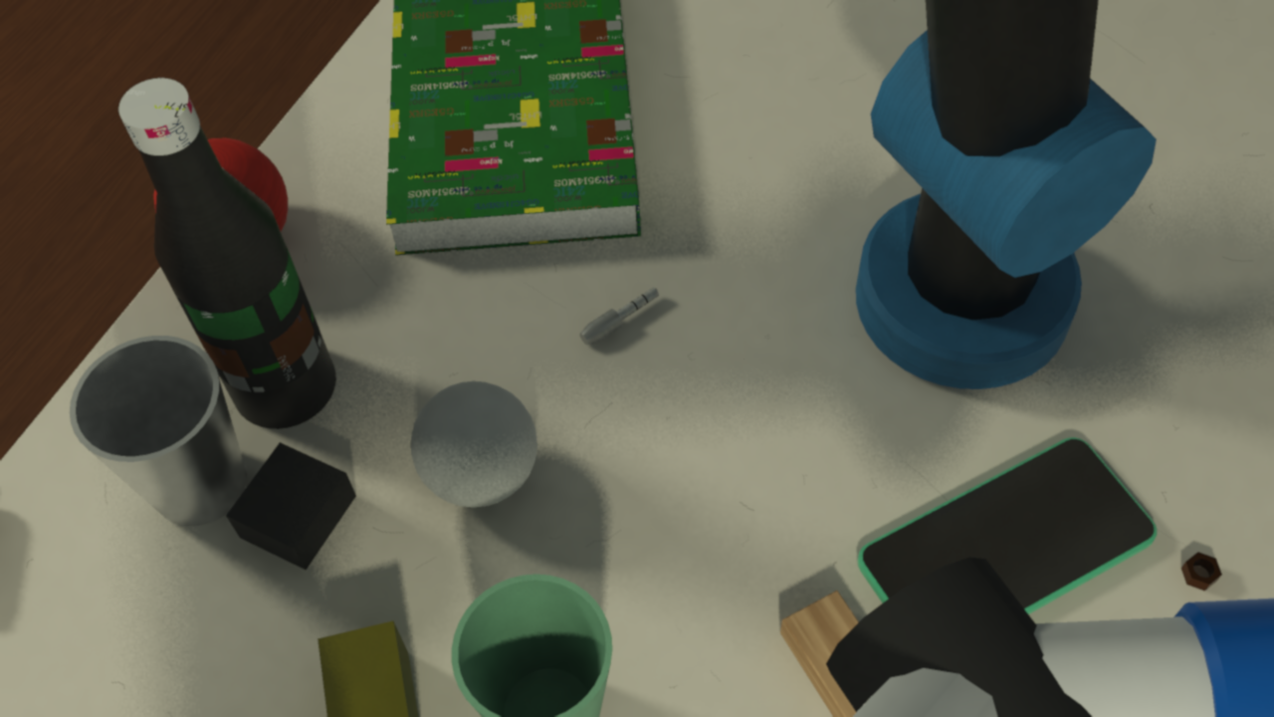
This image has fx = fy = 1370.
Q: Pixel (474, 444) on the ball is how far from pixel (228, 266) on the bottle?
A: ~14.8 centimetres
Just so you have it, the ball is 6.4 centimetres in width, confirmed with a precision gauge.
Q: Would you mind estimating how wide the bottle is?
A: 5.8 centimetres wide.
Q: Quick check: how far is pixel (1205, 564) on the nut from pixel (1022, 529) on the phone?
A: I get 9.3 centimetres.
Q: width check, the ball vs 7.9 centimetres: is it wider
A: nope
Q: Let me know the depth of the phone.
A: The depth is 71.3 centimetres.
